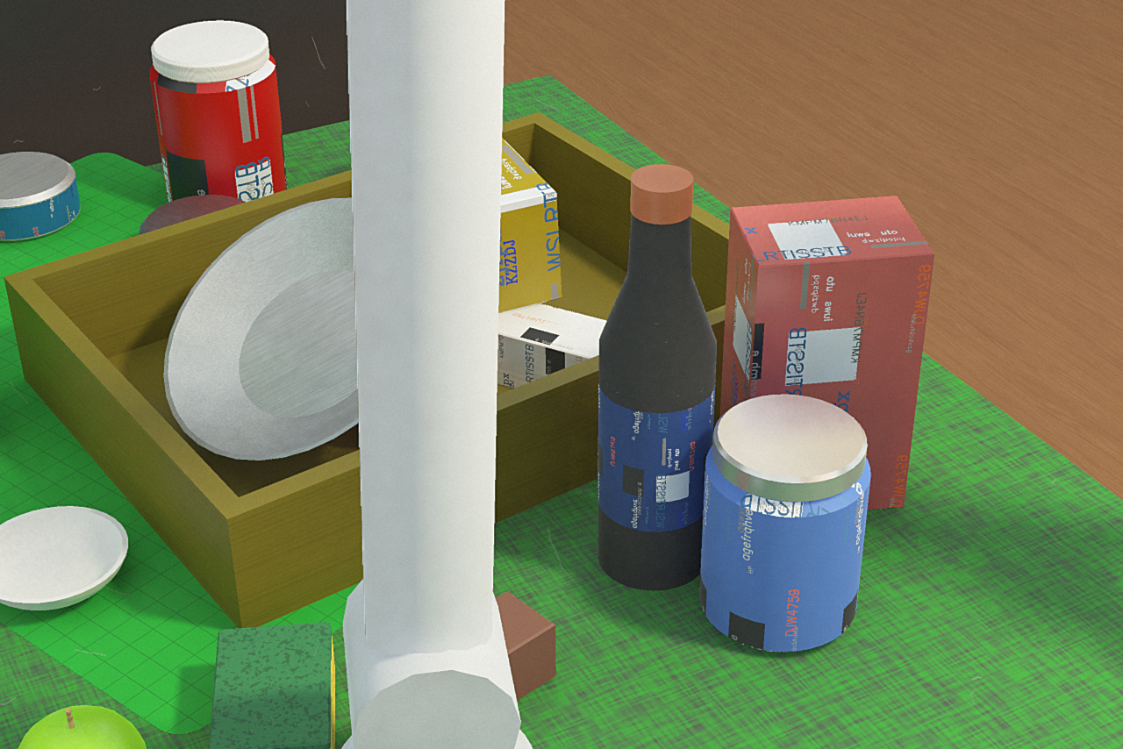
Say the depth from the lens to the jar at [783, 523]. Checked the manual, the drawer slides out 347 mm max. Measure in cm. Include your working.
Physical size ≈ 8.0 cm
Opposite edges: (702, 519), (864, 527)
Size in pixels = √((864 − 702)² + (527 − 519)²) = 162 px
Focal length ≈ 1790 px
Depth = focal length × physical size ÷ size in pixels = 1790 × 8.0 ÷ 162 = 88.4 cm
